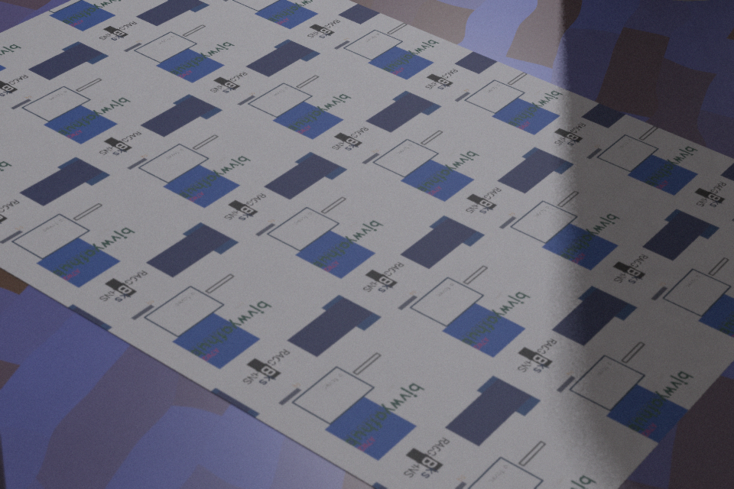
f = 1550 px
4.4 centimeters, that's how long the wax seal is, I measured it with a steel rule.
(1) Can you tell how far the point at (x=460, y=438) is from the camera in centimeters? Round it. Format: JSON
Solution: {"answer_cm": 42}
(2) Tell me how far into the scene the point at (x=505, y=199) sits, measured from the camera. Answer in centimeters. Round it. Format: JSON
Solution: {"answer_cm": 51}
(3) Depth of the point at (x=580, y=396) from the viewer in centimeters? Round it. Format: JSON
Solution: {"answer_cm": 43}
